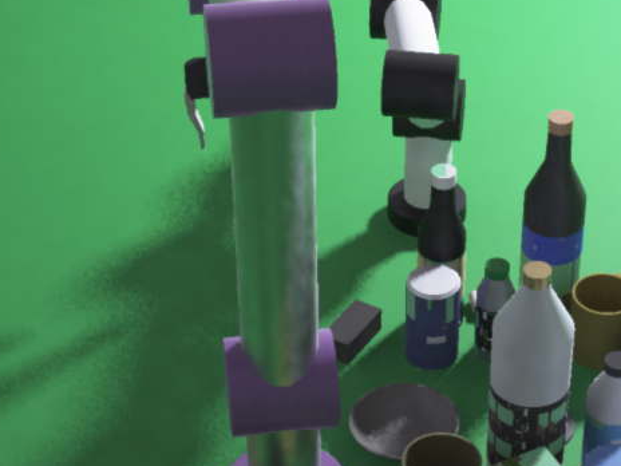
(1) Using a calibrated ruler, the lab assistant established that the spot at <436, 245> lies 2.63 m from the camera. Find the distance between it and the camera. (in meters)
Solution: 2.63
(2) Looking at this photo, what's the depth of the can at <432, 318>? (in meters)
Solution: 2.6
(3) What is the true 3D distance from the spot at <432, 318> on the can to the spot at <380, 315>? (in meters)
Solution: 0.13
